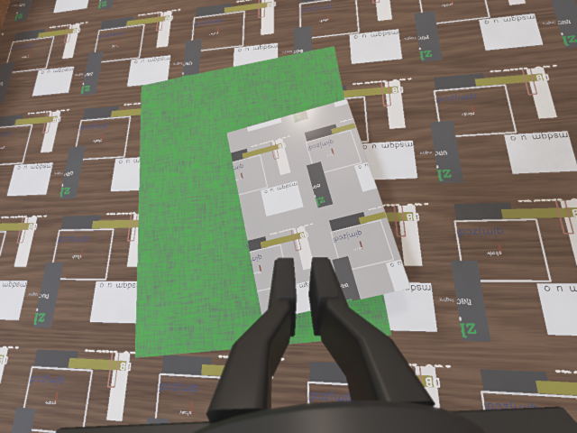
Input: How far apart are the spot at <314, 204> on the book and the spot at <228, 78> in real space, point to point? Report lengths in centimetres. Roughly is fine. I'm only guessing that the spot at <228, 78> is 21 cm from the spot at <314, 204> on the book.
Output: 26 cm
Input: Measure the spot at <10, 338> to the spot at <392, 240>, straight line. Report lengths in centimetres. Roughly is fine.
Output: 53 cm
